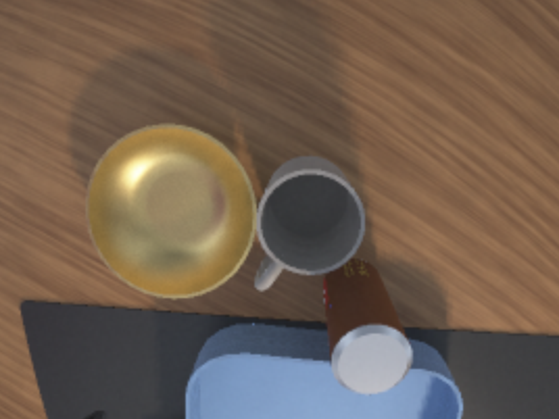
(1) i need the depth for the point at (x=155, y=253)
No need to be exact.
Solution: 38 cm
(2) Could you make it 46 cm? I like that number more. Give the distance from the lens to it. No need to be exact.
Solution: 38 cm
